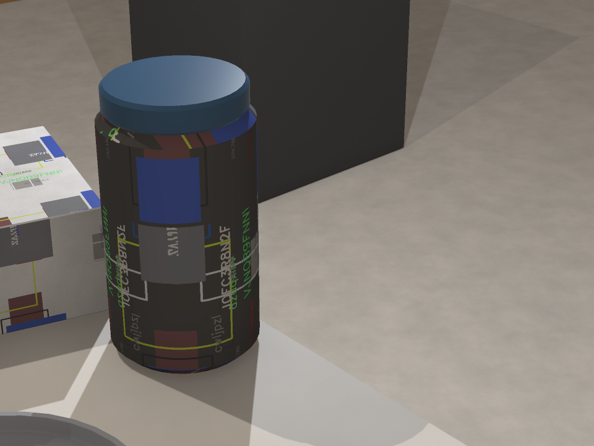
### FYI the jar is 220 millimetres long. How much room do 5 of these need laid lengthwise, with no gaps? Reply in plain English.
That comes to 1100 millimetres.

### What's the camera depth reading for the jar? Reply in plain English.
Measured from the camera, the jar is 822 millimetres away.

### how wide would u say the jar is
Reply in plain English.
The jar has a width of 107 millimetres.

